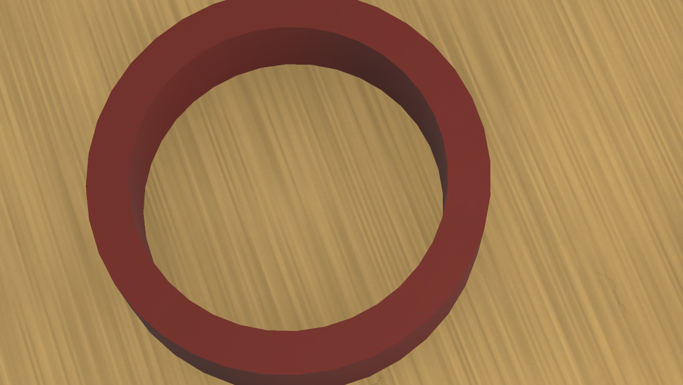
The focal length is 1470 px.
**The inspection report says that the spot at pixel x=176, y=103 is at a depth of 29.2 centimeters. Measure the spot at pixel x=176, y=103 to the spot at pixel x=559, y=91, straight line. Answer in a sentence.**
It comes to 7.7 centimeters.

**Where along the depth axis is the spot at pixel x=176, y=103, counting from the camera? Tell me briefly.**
From what you told me, 29.2 centimeters.

